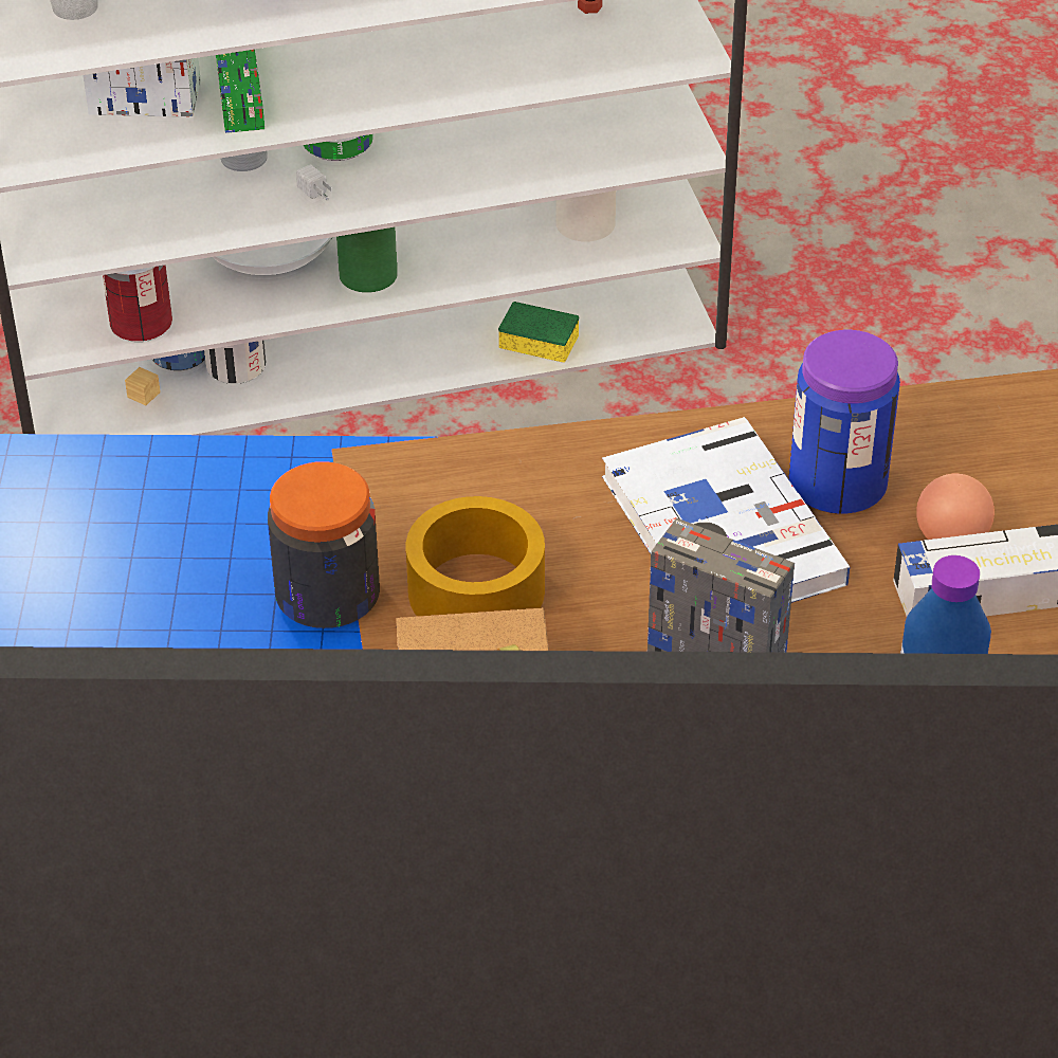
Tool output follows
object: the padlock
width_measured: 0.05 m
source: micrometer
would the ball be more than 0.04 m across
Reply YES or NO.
YES
